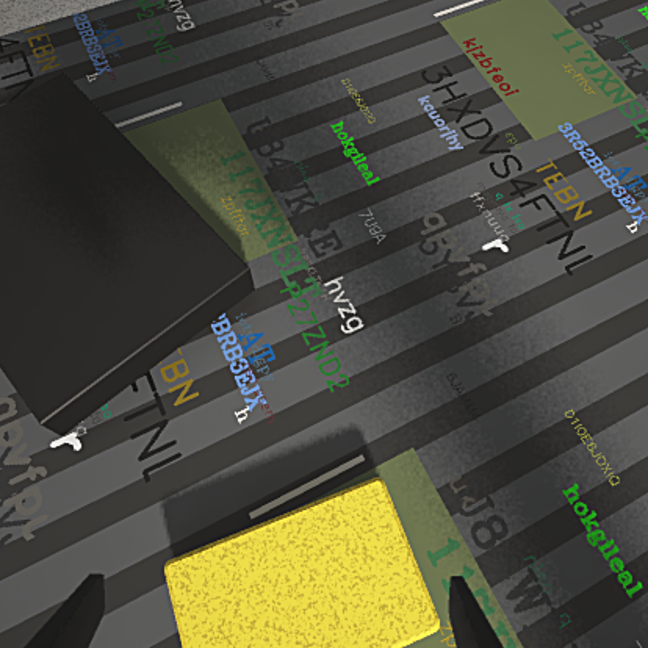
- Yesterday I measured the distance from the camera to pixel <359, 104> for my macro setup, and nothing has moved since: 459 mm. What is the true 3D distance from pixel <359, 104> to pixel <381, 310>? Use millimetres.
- approx. 177 mm
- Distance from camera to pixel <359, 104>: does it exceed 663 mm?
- no
